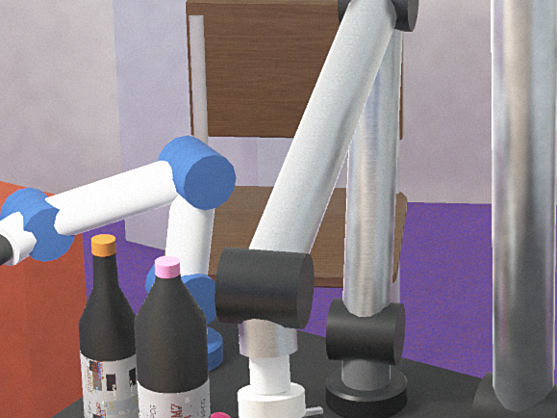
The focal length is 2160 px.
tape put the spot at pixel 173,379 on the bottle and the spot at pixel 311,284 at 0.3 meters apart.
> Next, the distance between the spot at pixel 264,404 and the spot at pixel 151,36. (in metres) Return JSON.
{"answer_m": 2.6}
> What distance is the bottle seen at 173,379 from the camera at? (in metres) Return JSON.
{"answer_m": 2.5}
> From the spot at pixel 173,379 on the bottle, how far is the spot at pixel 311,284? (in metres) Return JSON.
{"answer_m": 0.3}
